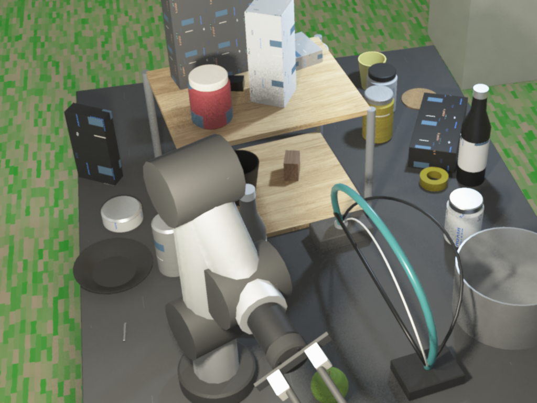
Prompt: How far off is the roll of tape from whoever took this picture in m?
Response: Roughly 1.98 m.

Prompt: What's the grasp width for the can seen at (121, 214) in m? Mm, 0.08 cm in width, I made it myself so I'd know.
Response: Roughly 0.08 m. The 0.08 cm figure must have the wrong number or unit.

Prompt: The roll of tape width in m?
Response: Roughly 0.06 m.

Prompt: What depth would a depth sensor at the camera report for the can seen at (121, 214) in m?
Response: Roughly 1.93 m.

